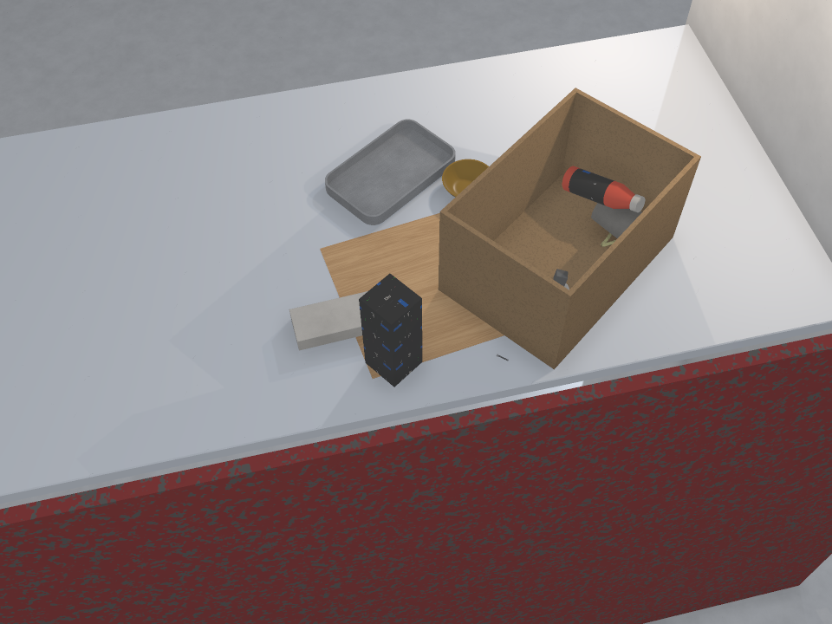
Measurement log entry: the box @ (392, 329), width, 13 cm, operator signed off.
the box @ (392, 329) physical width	13 cm.
